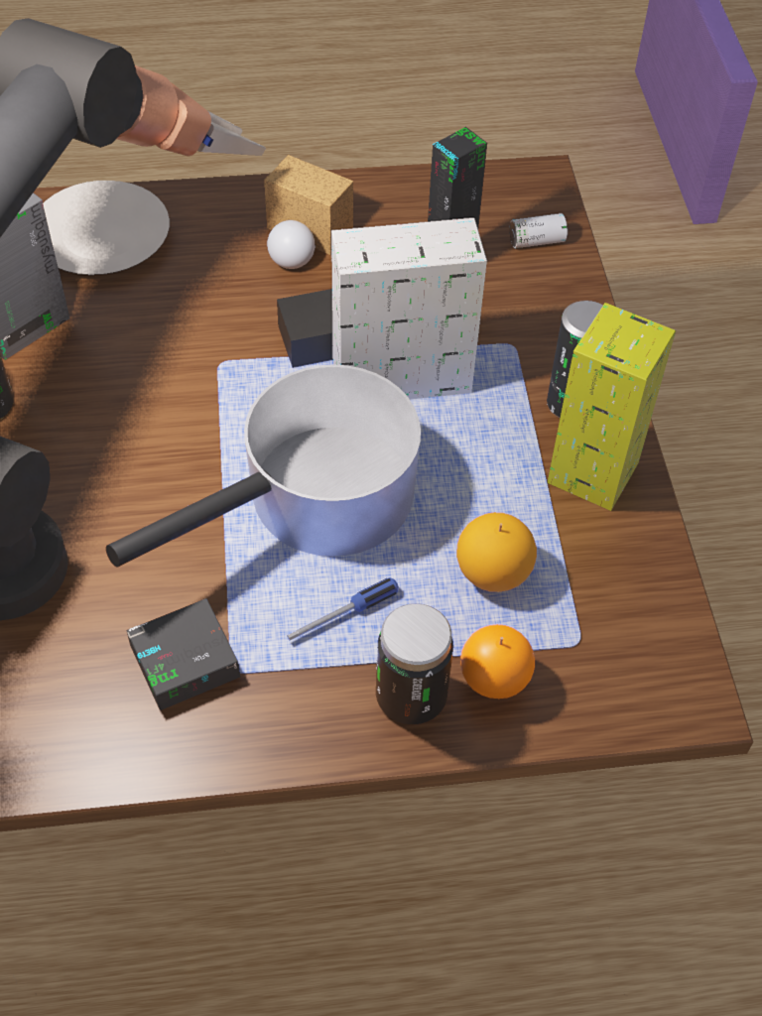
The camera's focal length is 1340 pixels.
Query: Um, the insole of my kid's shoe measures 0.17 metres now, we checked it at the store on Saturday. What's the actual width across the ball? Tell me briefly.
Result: It's about 0.05 metres across.
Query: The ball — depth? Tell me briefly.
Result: The ball sits about 1.51 metres away.
